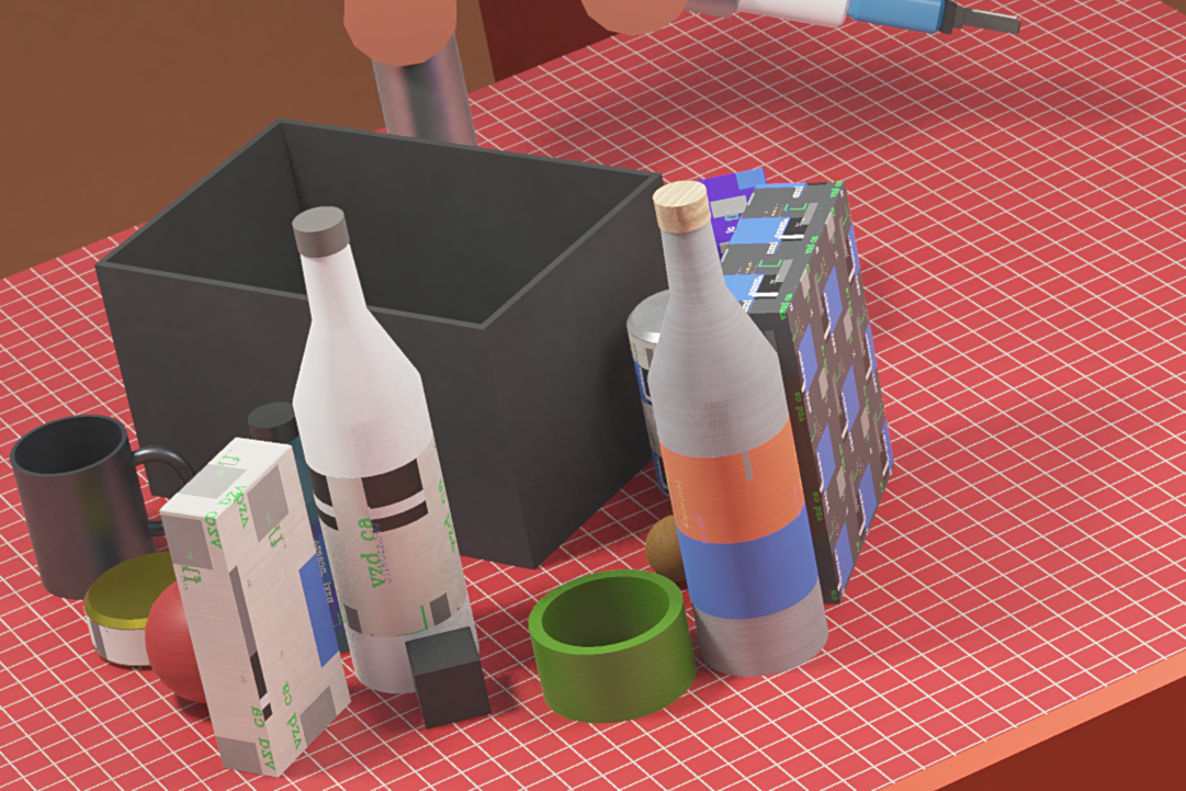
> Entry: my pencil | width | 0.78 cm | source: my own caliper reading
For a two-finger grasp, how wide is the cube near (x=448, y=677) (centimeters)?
The cube near (x=448, y=677) has a width of 4 cm.
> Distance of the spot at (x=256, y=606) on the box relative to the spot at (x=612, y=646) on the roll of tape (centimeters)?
The vector from the spot at (x=612, y=646) on the roll of tape to the spot at (x=256, y=606) on the box has a length of 21 cm.
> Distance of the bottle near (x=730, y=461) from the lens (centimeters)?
The distance between the lens and the bottle near (x=730, y=461) is 320 cm.
